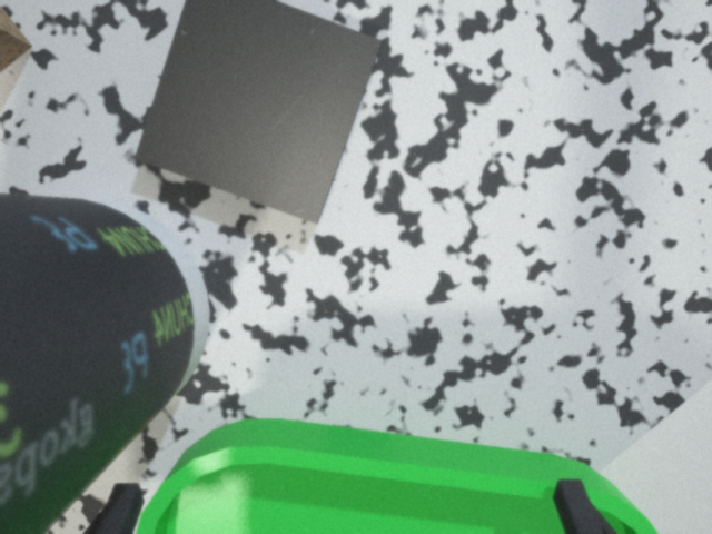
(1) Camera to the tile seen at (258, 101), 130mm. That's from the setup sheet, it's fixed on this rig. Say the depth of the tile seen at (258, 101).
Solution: 130mm
